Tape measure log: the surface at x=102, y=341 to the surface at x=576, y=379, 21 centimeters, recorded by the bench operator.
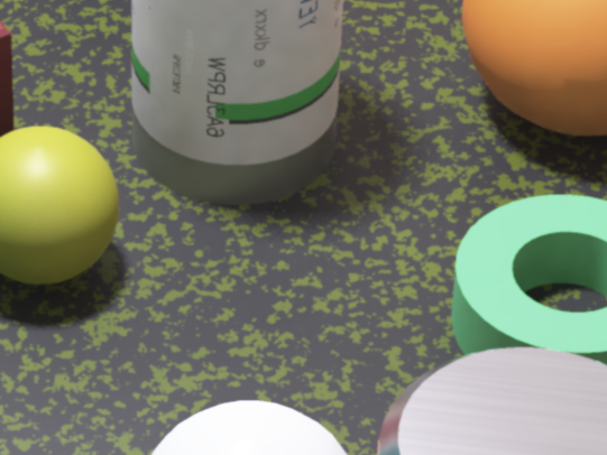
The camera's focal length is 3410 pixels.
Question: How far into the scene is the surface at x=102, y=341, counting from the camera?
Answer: 91 centimeters

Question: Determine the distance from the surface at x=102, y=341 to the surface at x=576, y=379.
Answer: 21 centimeters

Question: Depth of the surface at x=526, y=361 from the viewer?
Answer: 73.6 centimeters

